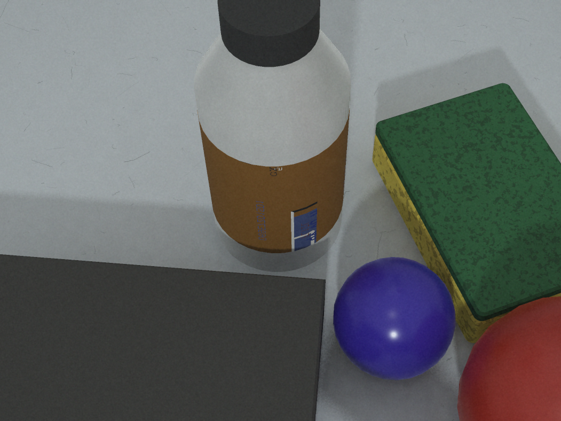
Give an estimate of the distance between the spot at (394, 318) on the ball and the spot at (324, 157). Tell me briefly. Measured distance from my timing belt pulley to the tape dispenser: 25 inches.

My estimate is 2.3 inches.

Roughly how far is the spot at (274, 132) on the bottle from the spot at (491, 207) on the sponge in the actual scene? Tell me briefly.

I'd say 4 inches.

